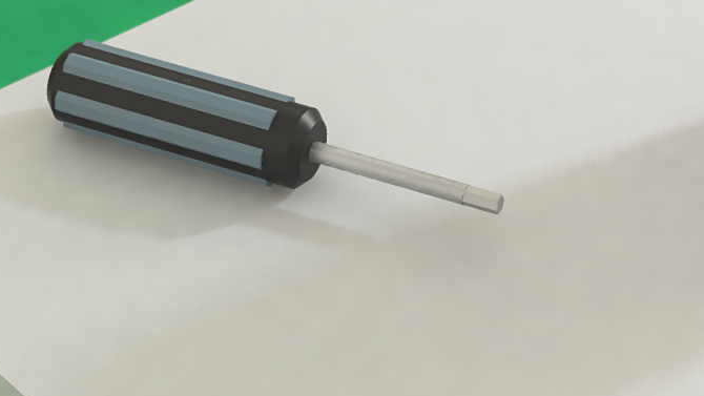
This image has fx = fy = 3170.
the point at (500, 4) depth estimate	93.8 centimeters
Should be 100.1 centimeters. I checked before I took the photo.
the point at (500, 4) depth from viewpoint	100.1 centimeters
